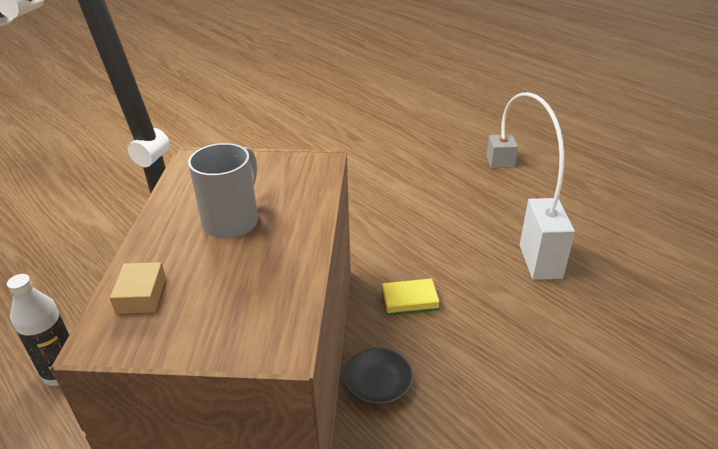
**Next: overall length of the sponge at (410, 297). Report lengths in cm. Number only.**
9.7

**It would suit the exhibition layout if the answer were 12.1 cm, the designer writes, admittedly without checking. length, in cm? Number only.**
9.7

